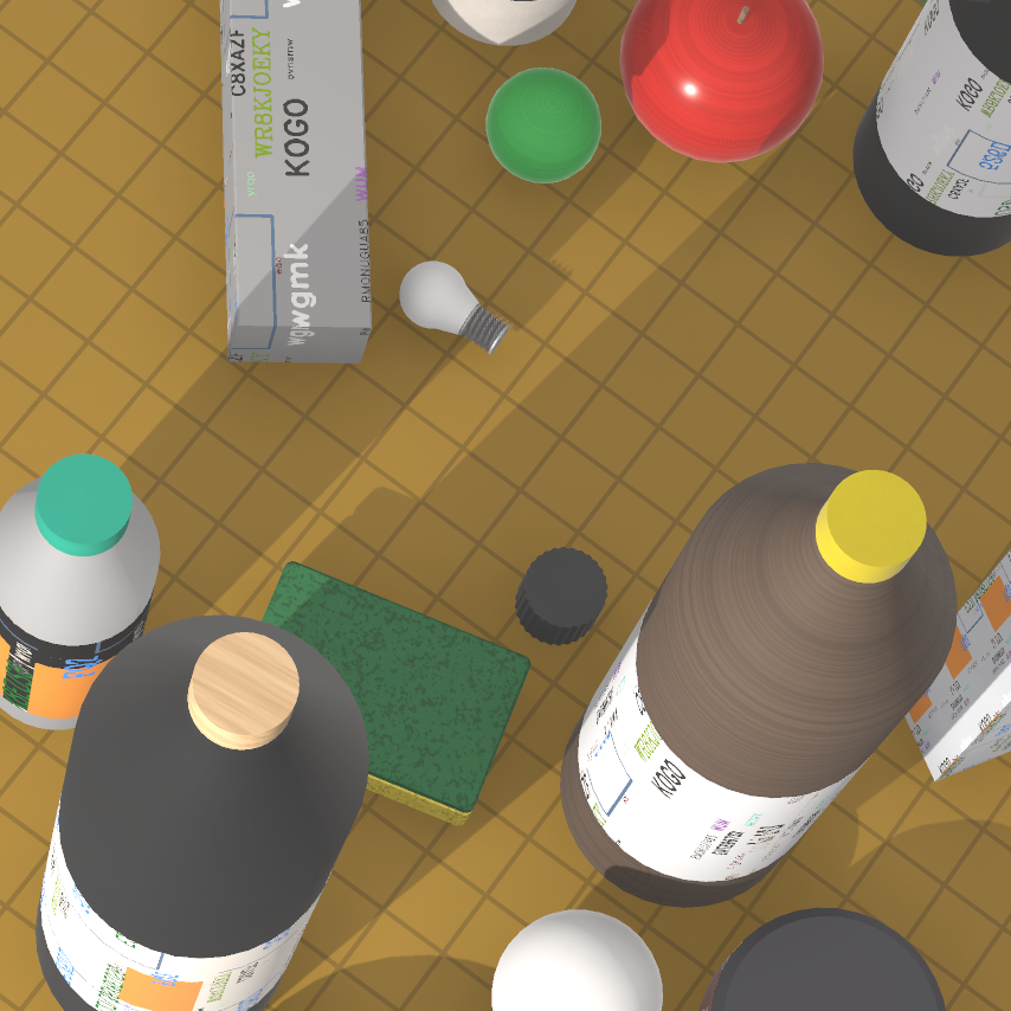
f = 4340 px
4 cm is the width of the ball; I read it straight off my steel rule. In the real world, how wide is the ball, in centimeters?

4 cm.

